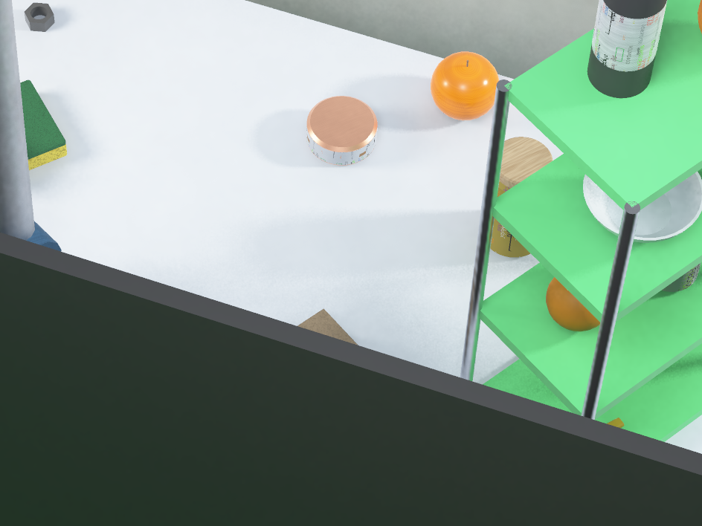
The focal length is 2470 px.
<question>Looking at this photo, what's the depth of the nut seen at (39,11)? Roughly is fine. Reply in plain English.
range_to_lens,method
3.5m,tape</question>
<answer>The stated value is 3.5m.</answer>
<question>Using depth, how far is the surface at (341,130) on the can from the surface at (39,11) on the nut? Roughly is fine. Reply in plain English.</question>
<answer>I get 0.5m.</answer>
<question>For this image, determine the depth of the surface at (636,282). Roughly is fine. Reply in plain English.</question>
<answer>2.7m from the camera.</answer>
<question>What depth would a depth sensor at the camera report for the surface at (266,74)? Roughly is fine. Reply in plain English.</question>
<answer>Depth: 3.5m.</answer>
